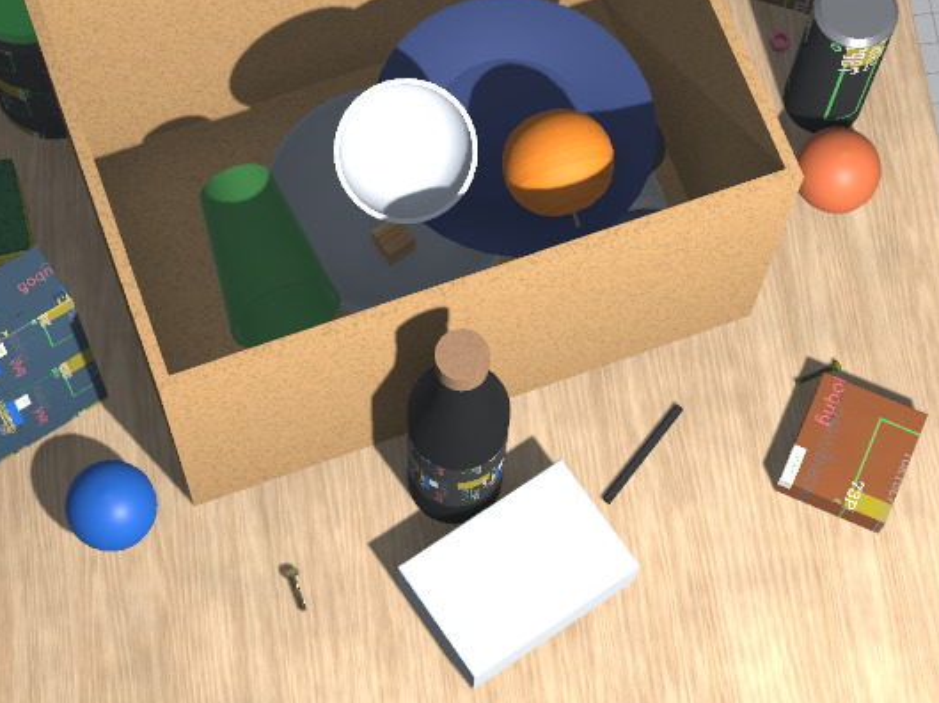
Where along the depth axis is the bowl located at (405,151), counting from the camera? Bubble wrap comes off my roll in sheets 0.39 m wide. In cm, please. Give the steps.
Real span ≈ 8.4 cm
Edges: (334, 150), (476, 150)
Span in pixels = 476 − 334 = 142 px
Focal length ≈ 2330 px
Depth = focal length × real span ÷ span in pixels = 2330 × 8.4 ÷ 142 = 137.8 cm
